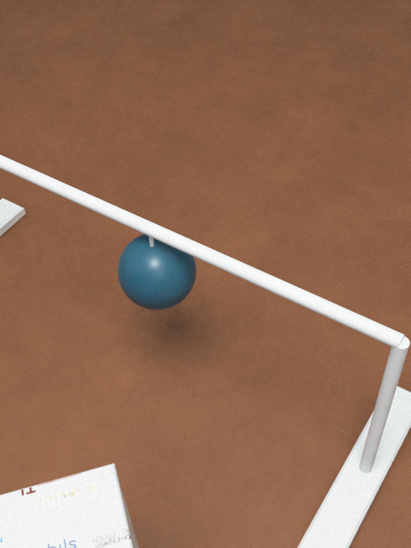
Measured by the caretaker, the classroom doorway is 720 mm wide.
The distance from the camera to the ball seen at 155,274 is 488 mm.
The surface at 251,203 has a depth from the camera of 743 mm.
